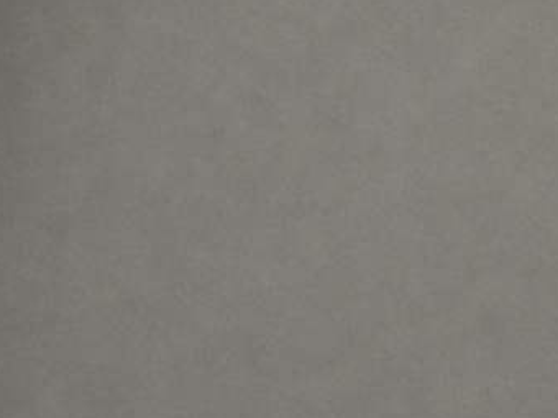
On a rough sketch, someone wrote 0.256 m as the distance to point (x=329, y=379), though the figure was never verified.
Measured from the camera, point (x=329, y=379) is 0.17 m away.
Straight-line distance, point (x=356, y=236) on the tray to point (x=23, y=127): 0.078 m.
